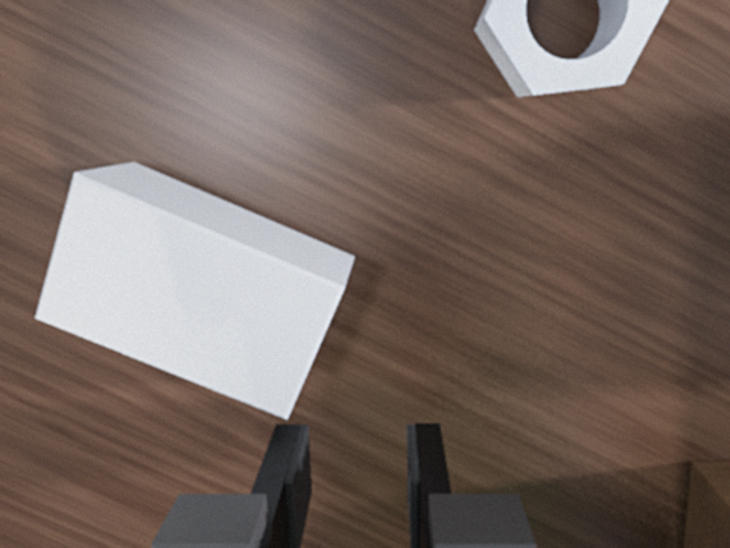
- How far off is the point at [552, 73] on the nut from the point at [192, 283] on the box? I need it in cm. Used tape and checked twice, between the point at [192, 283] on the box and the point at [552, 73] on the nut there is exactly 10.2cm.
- 10.2cm
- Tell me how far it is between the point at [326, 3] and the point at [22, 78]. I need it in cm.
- Around 9cm
